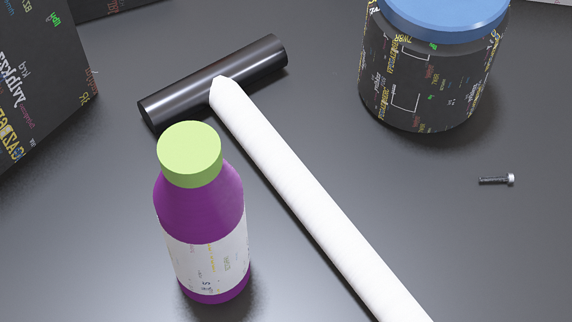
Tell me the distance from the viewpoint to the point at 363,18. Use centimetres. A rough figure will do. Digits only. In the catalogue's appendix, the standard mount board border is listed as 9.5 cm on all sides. 57
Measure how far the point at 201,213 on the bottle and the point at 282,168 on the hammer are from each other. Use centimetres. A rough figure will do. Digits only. 12
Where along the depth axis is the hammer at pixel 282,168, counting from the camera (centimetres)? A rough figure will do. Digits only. 47
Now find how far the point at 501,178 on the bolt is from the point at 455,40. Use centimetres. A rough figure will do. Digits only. 11
